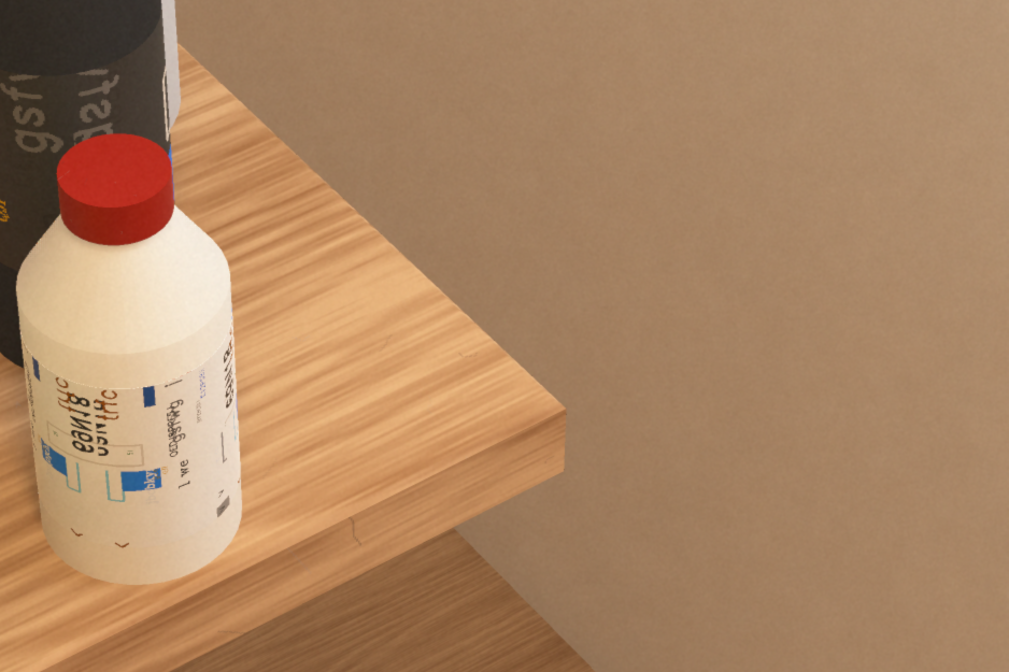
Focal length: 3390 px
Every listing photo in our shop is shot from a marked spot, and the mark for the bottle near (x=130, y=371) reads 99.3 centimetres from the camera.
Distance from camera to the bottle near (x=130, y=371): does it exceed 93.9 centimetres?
yep
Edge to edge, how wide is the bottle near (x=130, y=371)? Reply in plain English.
Width-wise, the bottle near (x=130, y=371) comes in at 6.3 centimetres.
